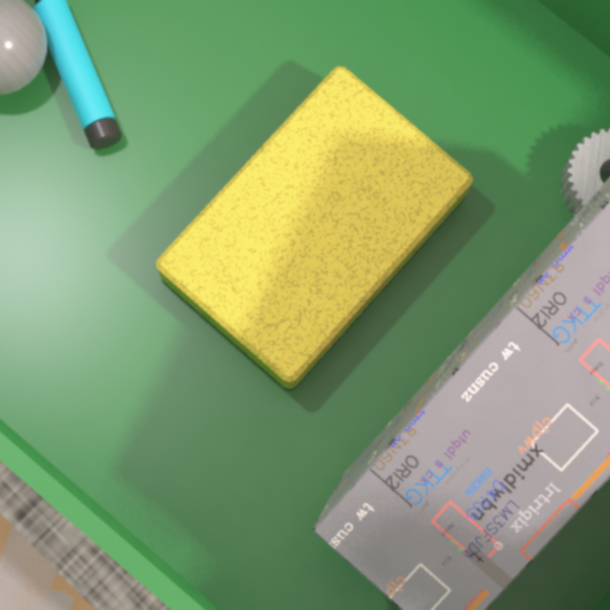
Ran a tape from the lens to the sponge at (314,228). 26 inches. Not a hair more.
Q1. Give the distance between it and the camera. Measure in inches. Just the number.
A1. 26

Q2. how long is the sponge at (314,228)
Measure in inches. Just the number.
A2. 4.6

